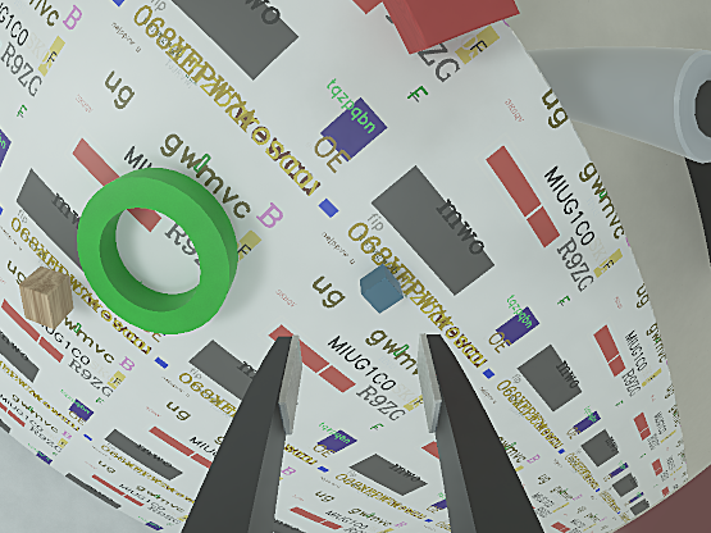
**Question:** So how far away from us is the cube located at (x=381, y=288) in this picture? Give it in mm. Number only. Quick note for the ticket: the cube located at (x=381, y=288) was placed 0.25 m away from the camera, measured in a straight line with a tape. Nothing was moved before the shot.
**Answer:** 250

